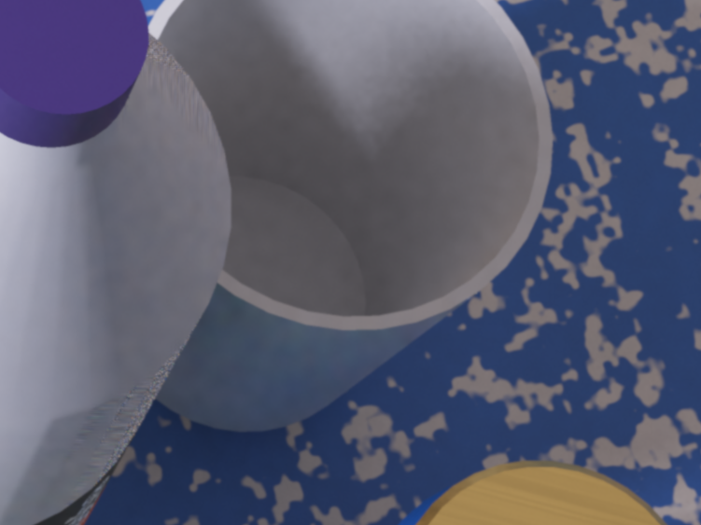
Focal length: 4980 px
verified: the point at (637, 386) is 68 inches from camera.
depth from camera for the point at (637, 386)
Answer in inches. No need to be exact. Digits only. 68
